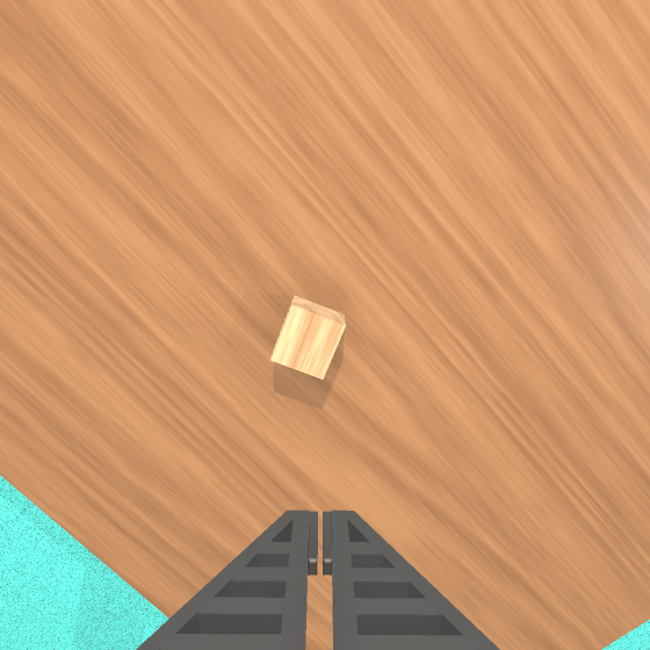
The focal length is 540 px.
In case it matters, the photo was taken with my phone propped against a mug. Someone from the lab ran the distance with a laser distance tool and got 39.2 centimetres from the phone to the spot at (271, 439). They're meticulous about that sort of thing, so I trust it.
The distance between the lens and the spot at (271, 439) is 39.2 centimetres.
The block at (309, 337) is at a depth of 34.2 centimetres.
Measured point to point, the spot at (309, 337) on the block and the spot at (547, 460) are 20.5 centimetres apart.
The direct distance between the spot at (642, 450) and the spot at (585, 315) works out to 11.7 centimetres.
